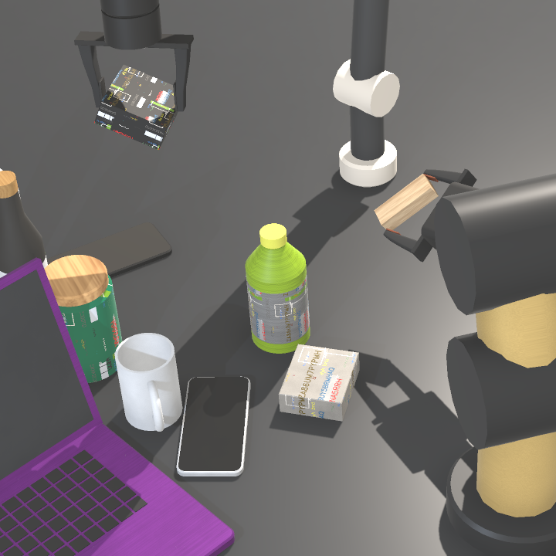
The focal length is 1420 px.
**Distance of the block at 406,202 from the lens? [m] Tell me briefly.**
1.62 m, roughly.

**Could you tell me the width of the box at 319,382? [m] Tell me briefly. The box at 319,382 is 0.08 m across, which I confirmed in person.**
0.08 m

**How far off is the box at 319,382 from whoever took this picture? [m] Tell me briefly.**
Depth: 1.64 m.

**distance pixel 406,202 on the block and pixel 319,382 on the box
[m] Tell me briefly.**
I get 0.24 m.

